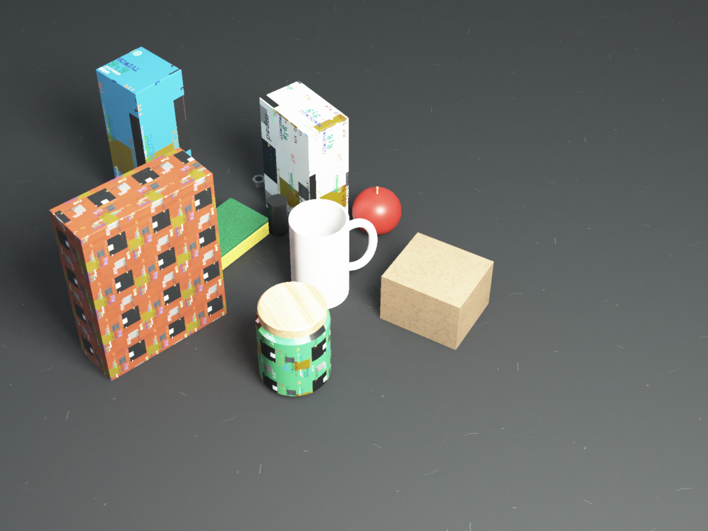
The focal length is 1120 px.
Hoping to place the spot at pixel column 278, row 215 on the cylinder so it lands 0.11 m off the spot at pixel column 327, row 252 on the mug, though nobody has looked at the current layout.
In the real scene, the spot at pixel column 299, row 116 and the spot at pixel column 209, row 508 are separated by 0.47 m, point to point.
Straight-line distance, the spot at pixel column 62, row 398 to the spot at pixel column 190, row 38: 0.73 m.
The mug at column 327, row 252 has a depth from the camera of 1.26 m.
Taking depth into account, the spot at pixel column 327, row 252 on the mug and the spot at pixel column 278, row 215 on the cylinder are 0.15 m apart.
